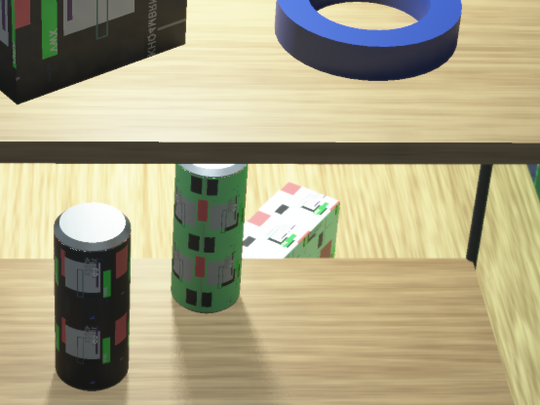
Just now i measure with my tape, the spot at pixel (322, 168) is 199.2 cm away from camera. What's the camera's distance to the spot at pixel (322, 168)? 199.2 cm.
